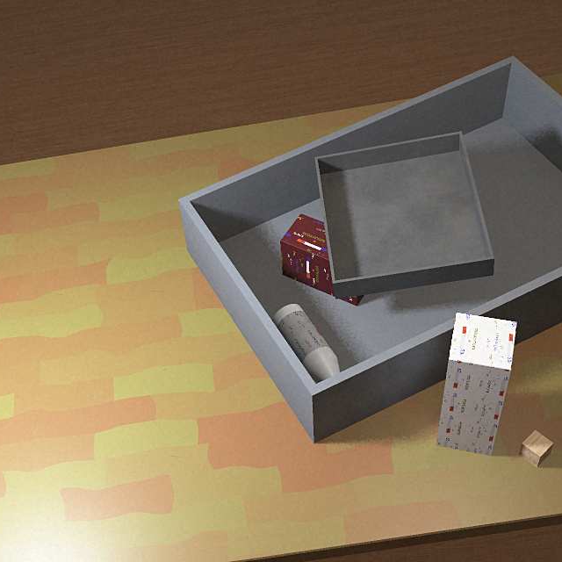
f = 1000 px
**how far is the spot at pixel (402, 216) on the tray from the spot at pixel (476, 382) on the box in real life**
33.7 cm

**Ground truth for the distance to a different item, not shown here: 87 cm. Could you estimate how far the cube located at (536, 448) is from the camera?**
127.3 cm

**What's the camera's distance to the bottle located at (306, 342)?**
139.4 cm

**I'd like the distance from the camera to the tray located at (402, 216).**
144.8 cm

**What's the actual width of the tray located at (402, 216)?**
21.9 cm

